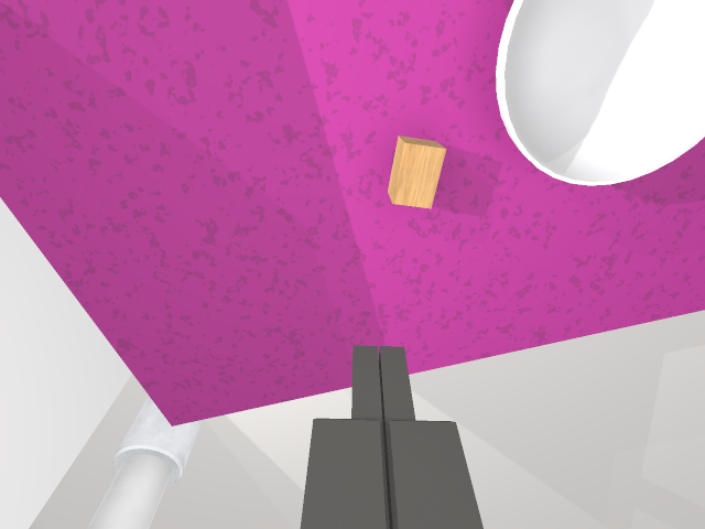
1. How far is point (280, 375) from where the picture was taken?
It's about 44.7 centimeters away.
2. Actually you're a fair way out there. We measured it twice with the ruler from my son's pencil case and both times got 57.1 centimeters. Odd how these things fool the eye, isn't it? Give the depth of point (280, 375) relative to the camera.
57.1 centimeters, going by the figure you gave.
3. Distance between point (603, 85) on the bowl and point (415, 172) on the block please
It comes to 21.9 centimeters.
